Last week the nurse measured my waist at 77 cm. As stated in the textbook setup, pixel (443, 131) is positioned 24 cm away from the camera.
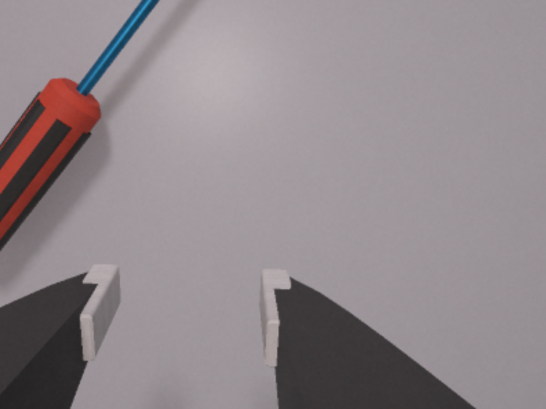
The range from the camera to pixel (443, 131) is 24 cm.
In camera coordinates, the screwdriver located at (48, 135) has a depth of 20 cm.
